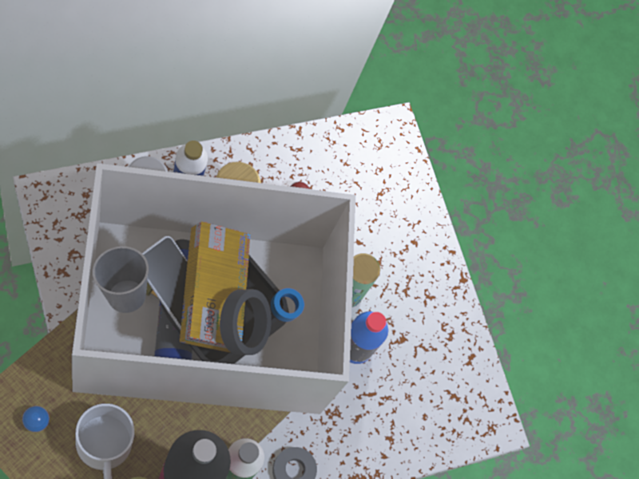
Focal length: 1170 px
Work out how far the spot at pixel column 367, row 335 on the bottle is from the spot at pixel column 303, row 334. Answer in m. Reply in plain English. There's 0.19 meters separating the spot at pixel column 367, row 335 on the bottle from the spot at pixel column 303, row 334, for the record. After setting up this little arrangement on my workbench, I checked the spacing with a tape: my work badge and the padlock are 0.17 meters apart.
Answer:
It comes to 0.19 meters.
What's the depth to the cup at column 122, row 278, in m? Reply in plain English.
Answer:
2.31 meters.
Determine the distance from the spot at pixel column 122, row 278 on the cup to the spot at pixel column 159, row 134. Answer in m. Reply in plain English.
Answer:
Straight line: 0.86 meters.
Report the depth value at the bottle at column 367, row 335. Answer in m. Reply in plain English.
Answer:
That's 2.39 meters.
